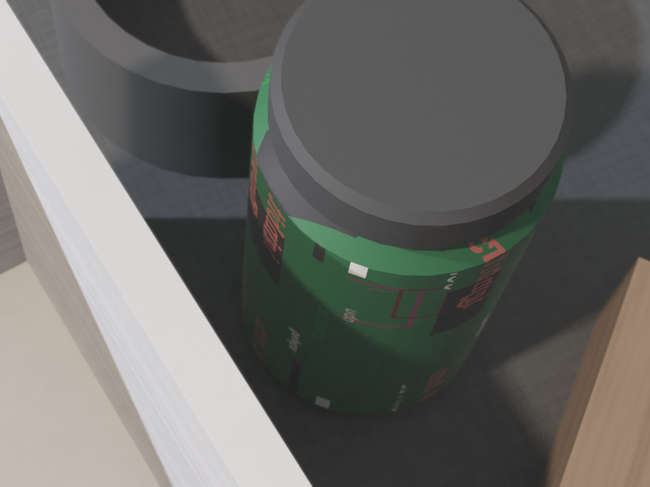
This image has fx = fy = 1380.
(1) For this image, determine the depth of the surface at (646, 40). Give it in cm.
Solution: about 42 centimeters
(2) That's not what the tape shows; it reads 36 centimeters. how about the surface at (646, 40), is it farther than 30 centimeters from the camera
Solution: yes
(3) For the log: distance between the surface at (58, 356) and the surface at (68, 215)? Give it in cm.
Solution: about 9 centimeters
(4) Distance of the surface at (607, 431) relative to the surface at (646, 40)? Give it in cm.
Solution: about 12 centimeters
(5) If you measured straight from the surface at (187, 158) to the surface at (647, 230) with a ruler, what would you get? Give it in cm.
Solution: about 11 centimeters
